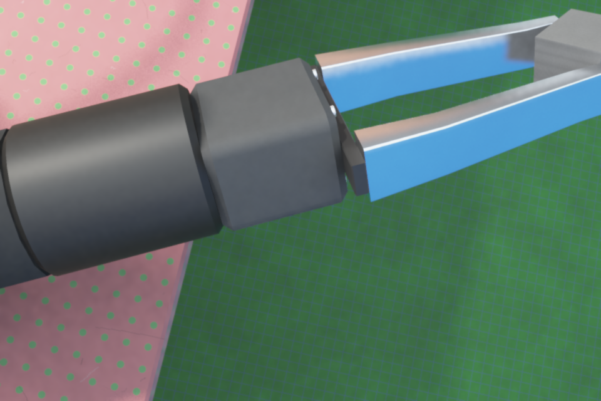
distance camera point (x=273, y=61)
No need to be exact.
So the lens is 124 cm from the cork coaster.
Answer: Roughly 109 cm.
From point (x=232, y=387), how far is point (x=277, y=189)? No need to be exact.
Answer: I'd say 74 cm.
